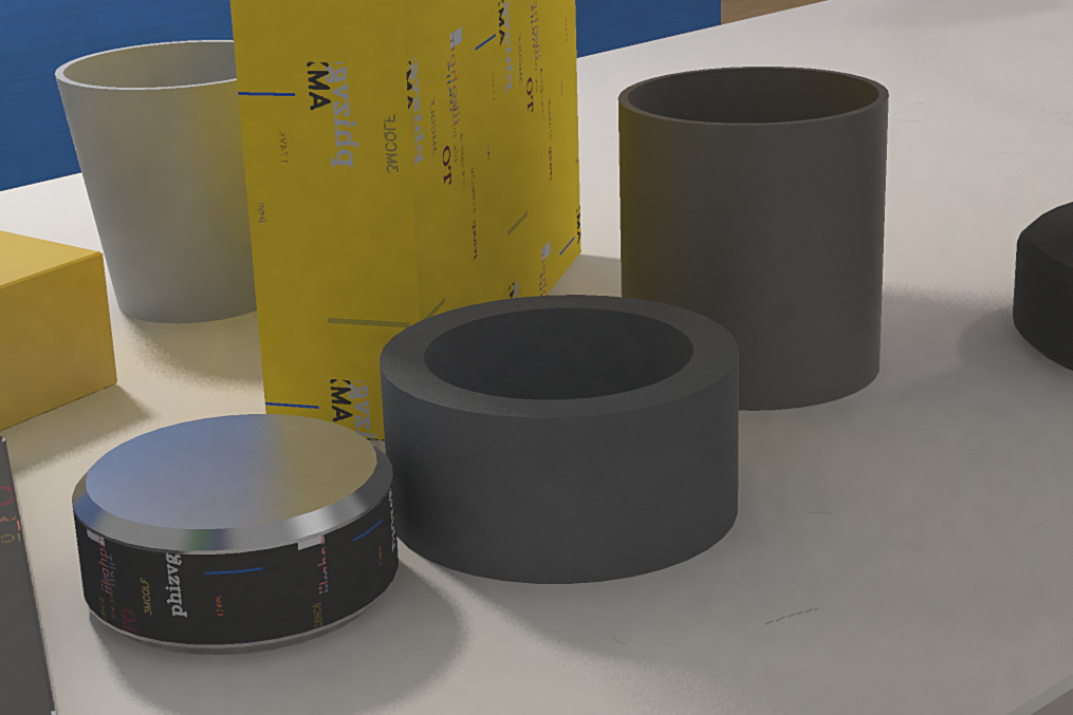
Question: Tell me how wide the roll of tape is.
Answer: 9.8 cm

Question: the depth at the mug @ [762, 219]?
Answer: 61 cm

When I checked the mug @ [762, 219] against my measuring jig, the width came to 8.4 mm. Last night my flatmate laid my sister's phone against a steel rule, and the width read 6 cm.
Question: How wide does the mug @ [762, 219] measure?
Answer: Roughly 8.4 cm. The 8.4 mm figure must have the wrong number or unit.

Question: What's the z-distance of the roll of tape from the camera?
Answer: 51.1 cm

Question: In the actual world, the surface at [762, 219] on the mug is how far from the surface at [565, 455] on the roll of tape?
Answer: 13.9 cm

